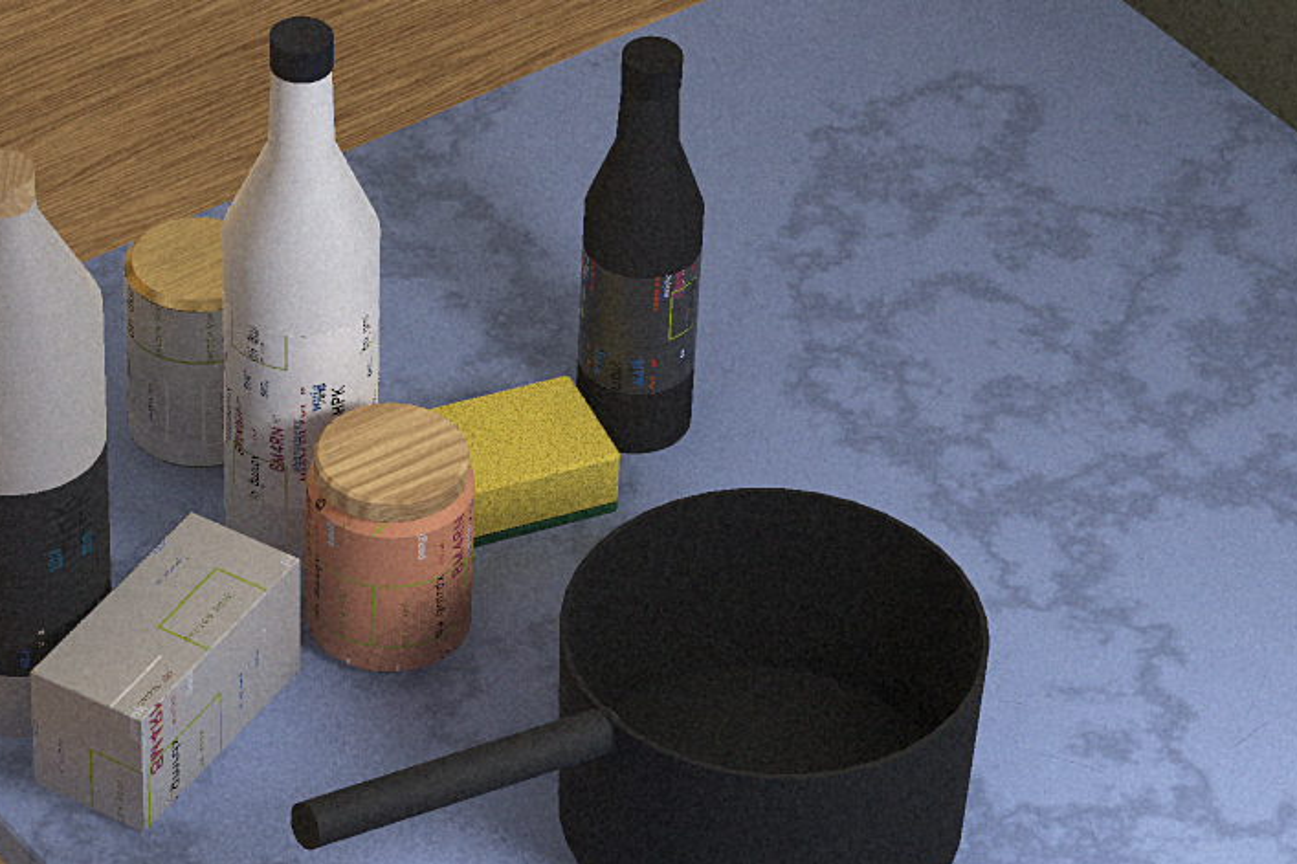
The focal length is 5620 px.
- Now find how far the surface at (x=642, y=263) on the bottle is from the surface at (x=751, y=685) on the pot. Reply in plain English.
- Straight line: 0.22 m.
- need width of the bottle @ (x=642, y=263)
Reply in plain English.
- Close to 0.06 m.
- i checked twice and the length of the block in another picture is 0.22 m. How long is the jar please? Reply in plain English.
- Around 0.13 m, longest side.
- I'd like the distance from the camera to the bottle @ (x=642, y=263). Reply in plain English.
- 2.79 m or so.
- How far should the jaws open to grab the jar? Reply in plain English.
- My estimate is 0.08 m.
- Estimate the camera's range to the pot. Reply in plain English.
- The camera is 2.74 m from the pot.
